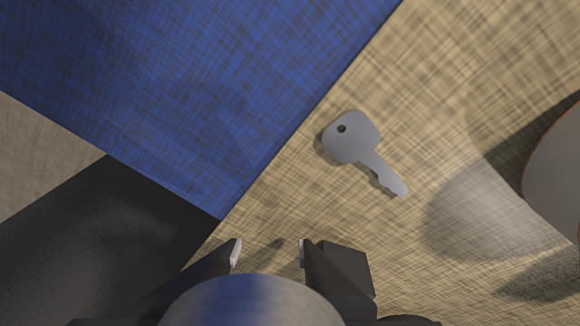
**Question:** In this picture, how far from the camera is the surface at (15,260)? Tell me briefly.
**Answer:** 289 mm or so.

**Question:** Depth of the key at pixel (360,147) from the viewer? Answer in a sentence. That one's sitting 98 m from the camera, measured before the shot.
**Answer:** 98 m can't be right. It looks like about 98 mm.

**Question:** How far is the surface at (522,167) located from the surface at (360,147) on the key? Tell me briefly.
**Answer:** roughly 77 mm

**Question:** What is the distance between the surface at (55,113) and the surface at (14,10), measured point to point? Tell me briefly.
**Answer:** Roughly 43 mm in a straight line.

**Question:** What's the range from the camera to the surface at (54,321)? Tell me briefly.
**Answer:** 279 mm or so.

